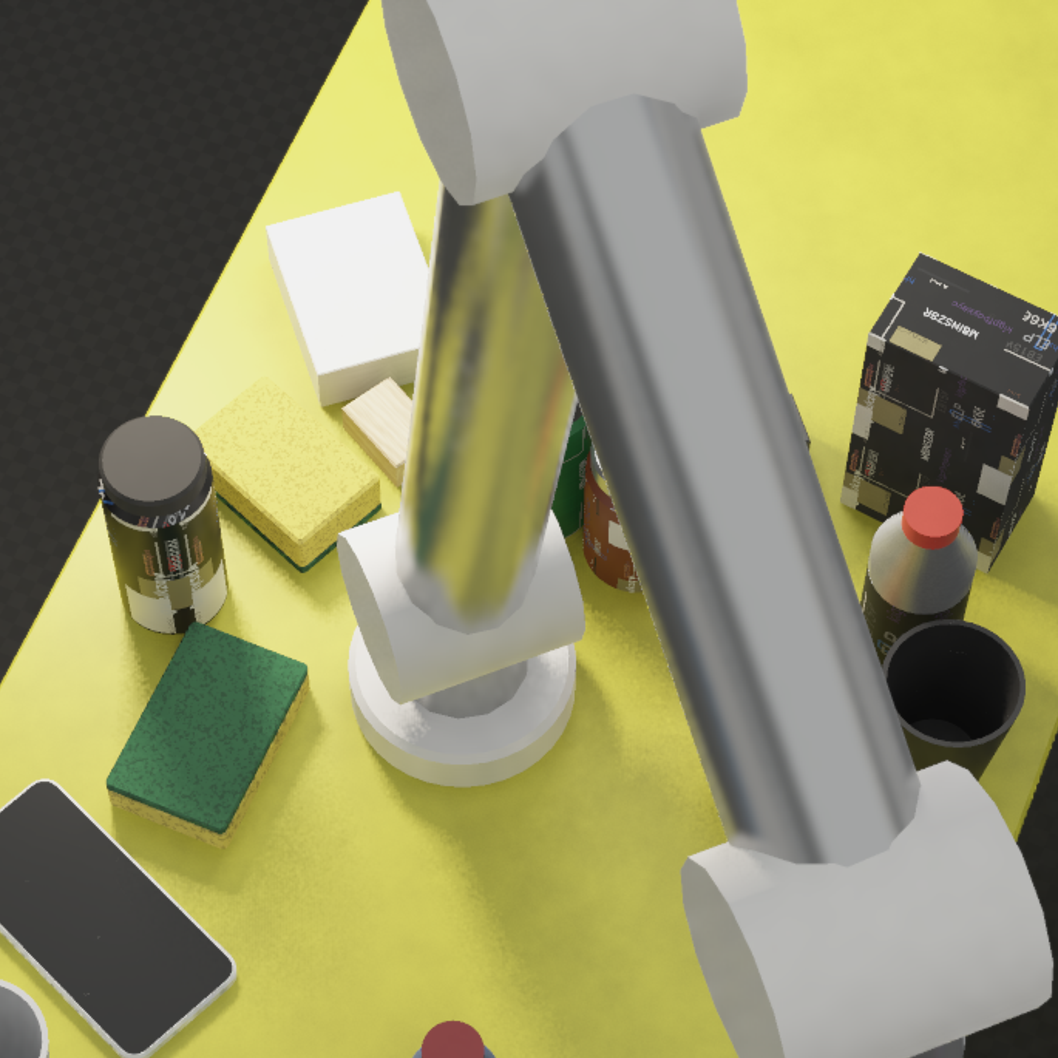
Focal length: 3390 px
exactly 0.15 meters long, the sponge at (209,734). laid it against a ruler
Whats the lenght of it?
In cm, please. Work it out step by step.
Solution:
Actual size ≈ 15.0 cm (your figure)
Answer: 15.0 cm
